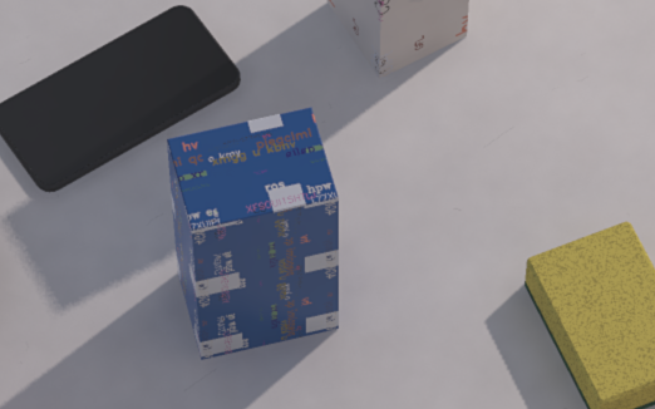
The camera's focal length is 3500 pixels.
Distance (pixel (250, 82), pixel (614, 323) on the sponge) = 30 centimeters
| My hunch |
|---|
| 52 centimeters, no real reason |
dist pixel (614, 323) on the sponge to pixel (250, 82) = 30 centimeters
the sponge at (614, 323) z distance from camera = 216 centimeters
